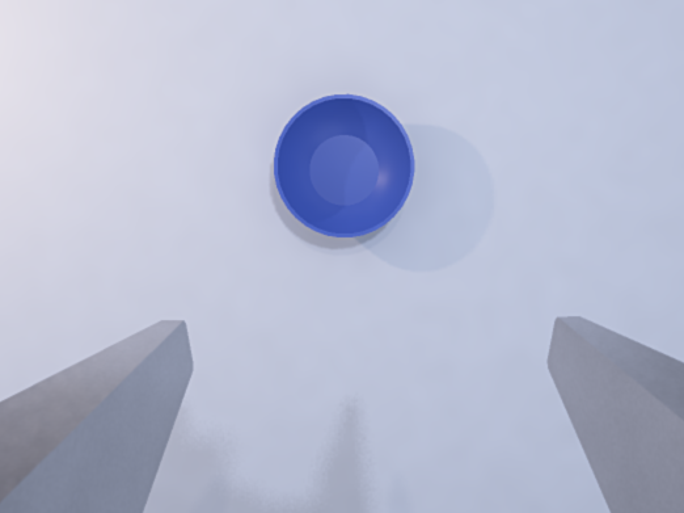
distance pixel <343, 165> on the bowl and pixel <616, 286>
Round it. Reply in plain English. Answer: About 10 inches.
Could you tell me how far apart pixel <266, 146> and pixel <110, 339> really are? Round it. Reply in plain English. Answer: About 8 inches, straight-line.
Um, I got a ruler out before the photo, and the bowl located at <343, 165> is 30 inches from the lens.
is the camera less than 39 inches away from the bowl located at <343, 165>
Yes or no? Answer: yes
